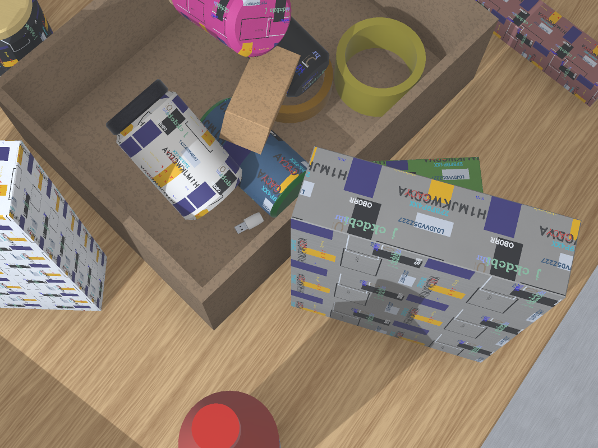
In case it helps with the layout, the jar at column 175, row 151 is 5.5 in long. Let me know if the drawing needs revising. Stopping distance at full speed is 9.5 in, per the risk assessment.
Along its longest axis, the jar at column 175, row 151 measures 5.5 in.
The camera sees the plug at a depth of 38.9 in.
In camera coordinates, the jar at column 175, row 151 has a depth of 34.8 in.
